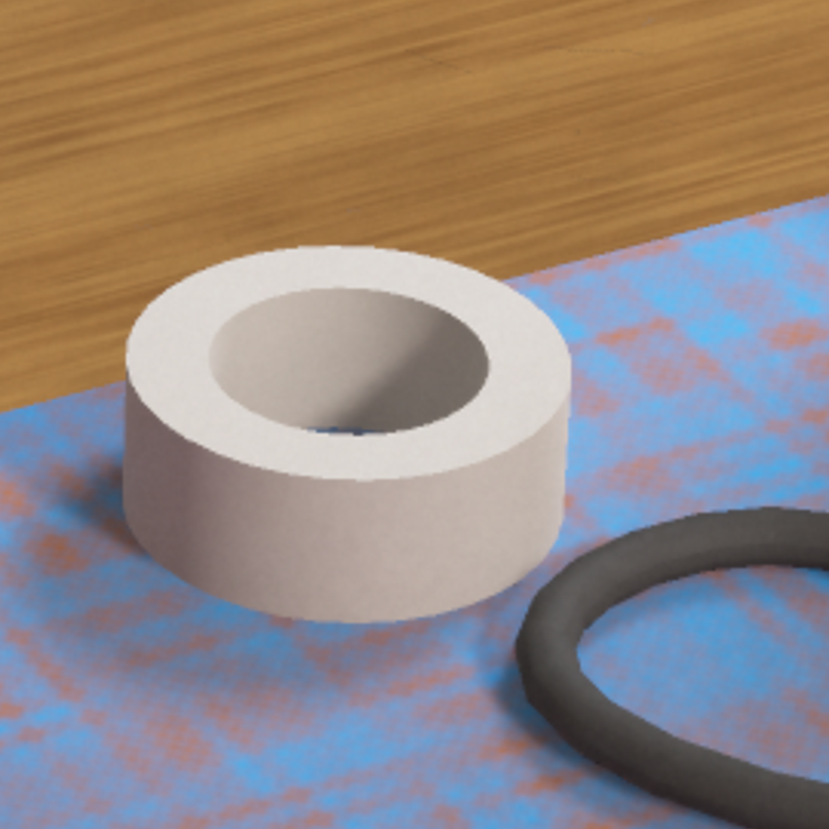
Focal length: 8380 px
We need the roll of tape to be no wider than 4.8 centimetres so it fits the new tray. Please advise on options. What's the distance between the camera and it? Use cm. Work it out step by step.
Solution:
Physical span ≈ 5.0 cm
Edges: (124, 434), (566, 434)
Span in the image = 566 - 124 = 442 px
Depth = focal length × physical span / span in the image = 8380 × 5.0 / 442 = 94.8 cm
